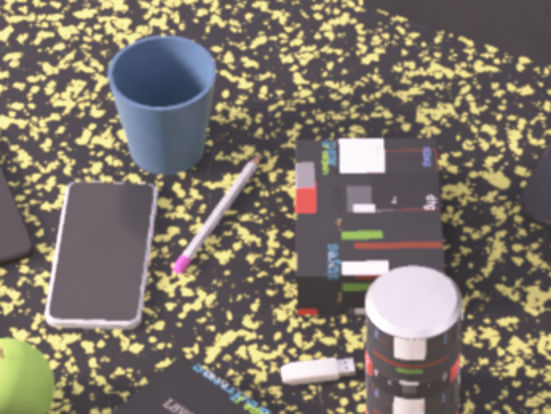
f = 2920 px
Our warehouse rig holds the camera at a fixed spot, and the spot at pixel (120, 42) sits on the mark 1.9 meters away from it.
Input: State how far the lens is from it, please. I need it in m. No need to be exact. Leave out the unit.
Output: 1.9
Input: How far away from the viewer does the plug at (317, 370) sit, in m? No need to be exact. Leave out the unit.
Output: 1.7
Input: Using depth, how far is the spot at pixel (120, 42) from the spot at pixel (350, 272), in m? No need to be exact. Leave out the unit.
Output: 0.3
